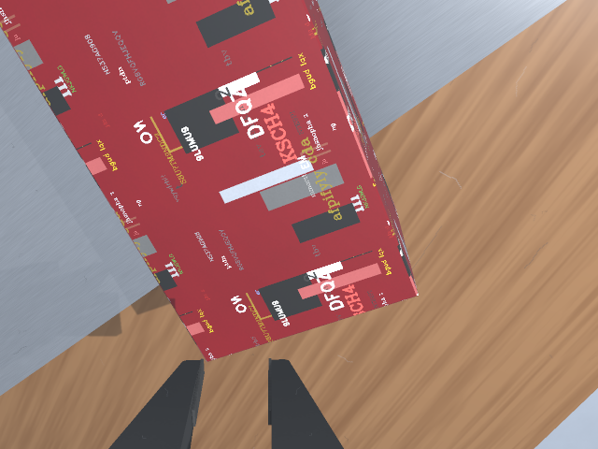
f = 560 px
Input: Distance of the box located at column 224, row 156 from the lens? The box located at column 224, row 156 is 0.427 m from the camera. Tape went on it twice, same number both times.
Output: 0.427 m.
